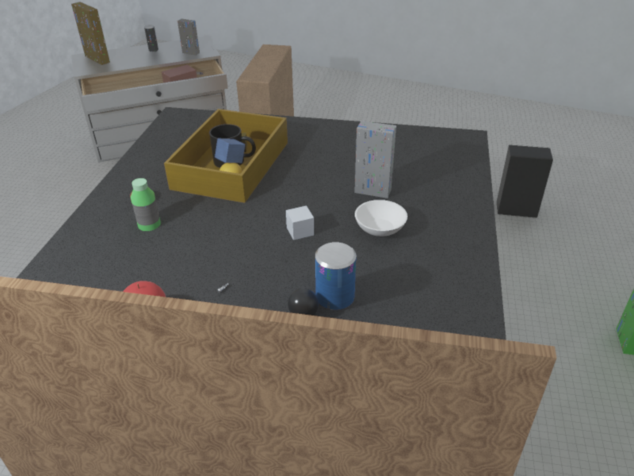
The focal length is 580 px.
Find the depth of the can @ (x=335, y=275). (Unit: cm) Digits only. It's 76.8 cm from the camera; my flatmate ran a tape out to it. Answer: 76.8
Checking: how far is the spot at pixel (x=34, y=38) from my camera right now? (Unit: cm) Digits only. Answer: 281.2
